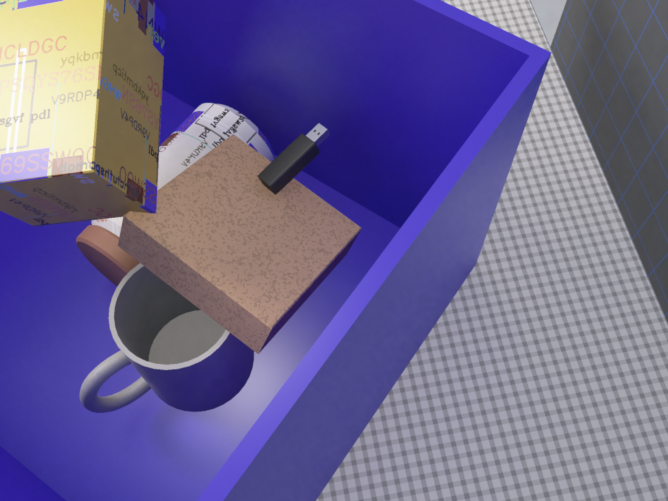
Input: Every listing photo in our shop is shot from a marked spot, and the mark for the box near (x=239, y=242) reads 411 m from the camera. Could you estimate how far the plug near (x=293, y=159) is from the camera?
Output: Roughly 433 mm
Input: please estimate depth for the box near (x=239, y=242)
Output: I think there's been a mix-up: it looks like 411 mm, not 411 m.
